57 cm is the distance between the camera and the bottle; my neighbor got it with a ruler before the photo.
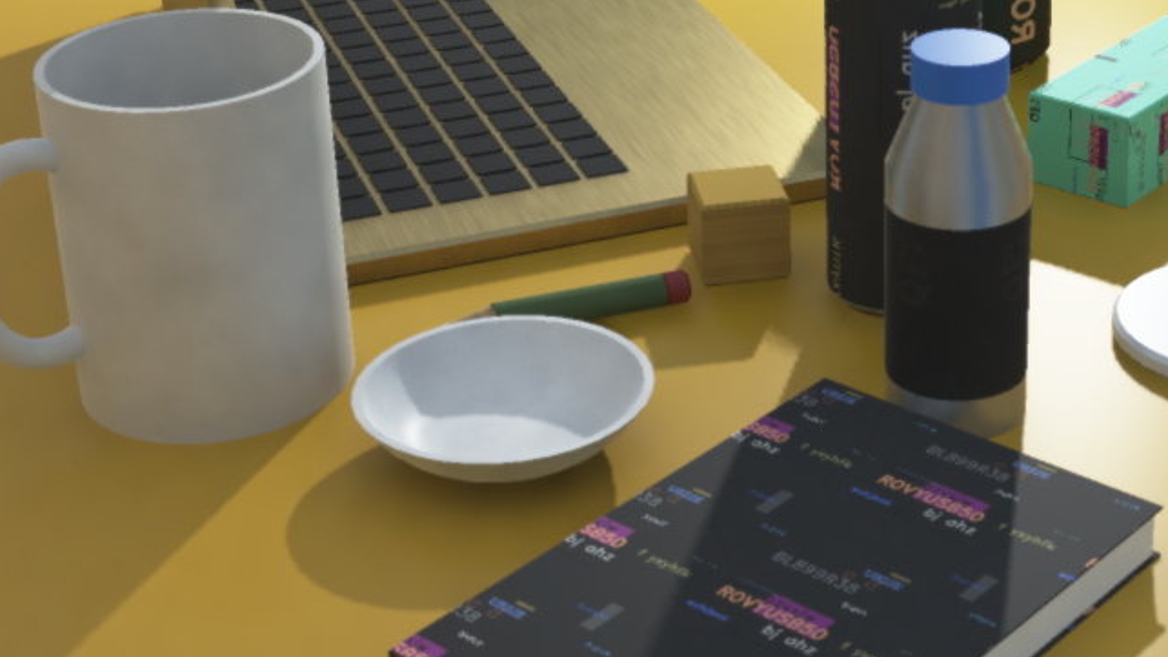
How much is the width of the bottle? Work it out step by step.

Distance ≈ 57.0 cm (as stated)
Endpoints: (885, 233), (1030, 233)
Size in the image = 1030 − 885 = 145 px
Focal length ≈ 2430 px
True size = distance × size in the image / focal length = 57.0 × 145 / 2430 = 3.4 cm
